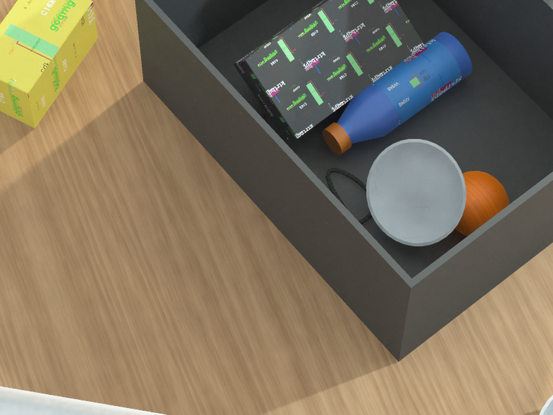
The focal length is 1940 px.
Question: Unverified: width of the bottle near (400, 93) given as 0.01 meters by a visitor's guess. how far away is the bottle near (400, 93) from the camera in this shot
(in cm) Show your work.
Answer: True size: about 4.9 cm
Edge pixels: (381, 77), (410, 116)
Apparent size = sqrt((410 - 381)^2 + (116 - 77)^2) = 49 px
Distance from the camera = focal length * true size / apparent size = 1940 * 4.9 / 49 = 194.0 cm
